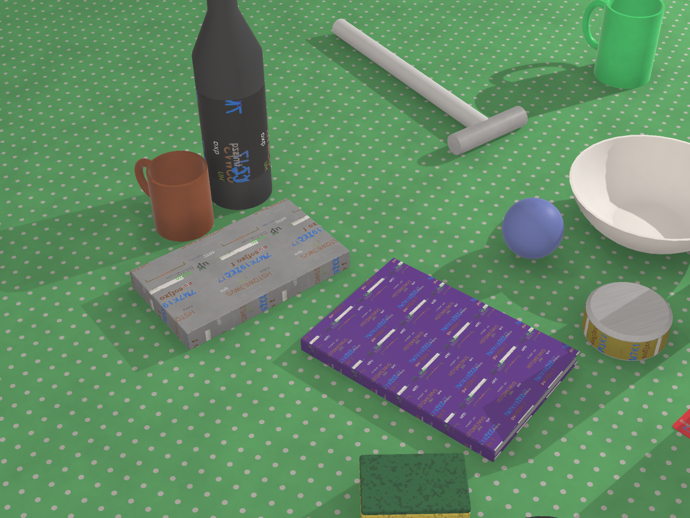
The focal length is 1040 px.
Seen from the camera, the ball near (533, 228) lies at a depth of 109.4 centimeters.
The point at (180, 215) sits 114.3 centimeters from the camera.
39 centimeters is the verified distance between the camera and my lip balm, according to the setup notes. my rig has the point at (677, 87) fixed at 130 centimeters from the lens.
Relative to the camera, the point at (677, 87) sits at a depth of 130 centimeters.
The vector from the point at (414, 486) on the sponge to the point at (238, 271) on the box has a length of 30.8 centimeters.
